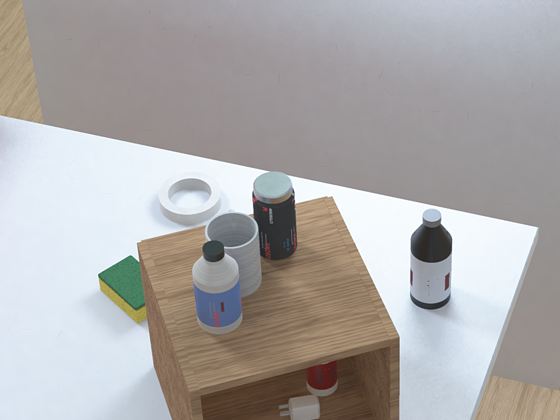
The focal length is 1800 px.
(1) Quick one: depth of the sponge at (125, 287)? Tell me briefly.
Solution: Depth: 2.95 m.
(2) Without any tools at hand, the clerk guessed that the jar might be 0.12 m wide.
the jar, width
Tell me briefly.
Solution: Around 0.06 m, I'd say.
